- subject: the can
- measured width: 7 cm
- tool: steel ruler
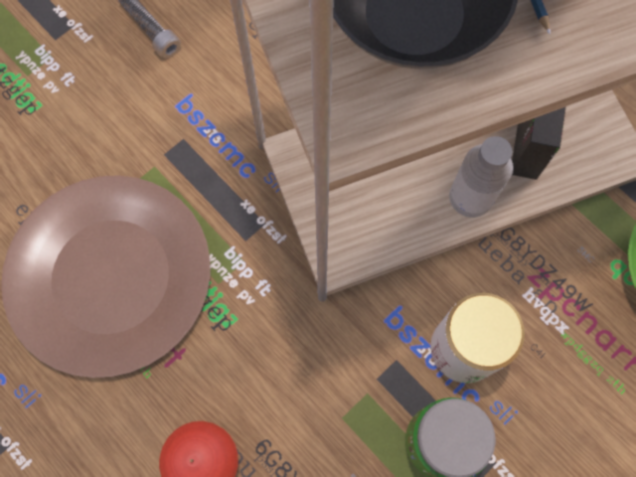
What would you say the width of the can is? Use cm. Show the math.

Real size = 7.0 cm (as stated)
There's nothing to calculate: the width is 7.0 cm.
